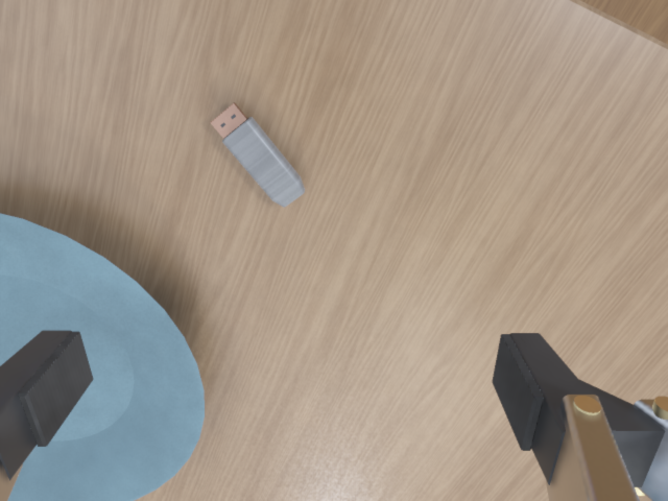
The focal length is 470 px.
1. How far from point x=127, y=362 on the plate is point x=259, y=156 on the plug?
15.1 centimeters
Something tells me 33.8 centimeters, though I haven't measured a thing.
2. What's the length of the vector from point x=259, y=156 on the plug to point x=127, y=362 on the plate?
15.1 centimeters
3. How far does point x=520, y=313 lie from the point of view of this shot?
26.1 centimeters
